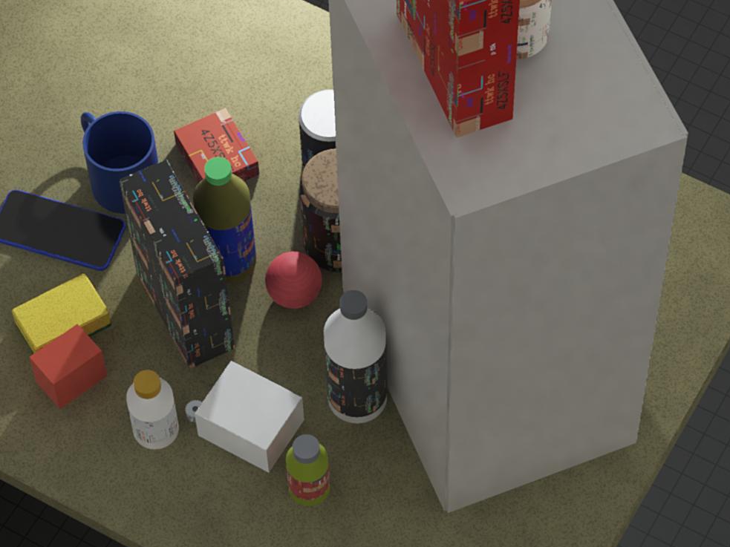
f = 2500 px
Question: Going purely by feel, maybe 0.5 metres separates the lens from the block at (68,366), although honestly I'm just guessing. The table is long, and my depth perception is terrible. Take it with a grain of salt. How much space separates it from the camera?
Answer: ~2.85 metres.

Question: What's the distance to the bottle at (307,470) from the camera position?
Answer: ~2.76 metres.

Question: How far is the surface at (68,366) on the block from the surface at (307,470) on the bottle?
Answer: ~0.31 metres.

